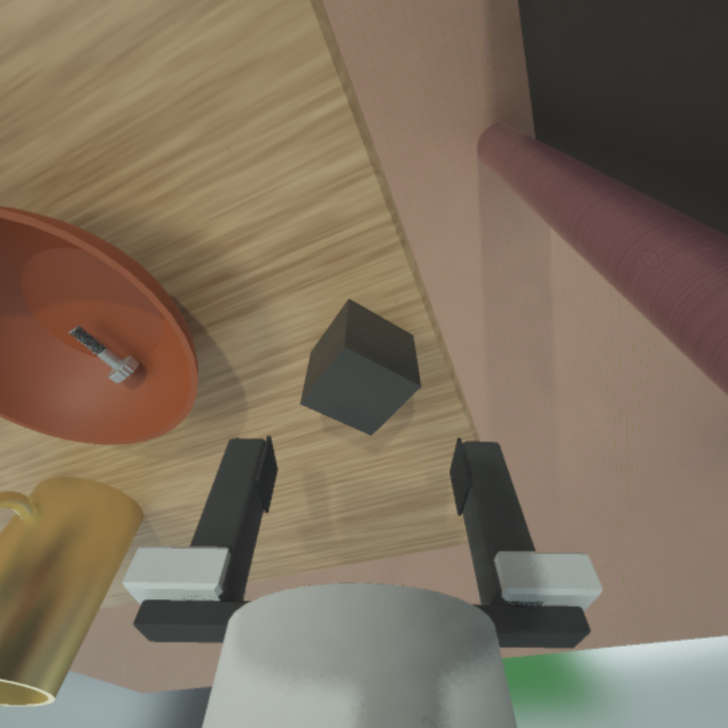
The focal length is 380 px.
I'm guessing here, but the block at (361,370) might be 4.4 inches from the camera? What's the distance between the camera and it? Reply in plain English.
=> The depth is 6.2 inches.
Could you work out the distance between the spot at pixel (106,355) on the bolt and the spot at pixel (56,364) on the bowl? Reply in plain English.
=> Close to 1.3 inches.
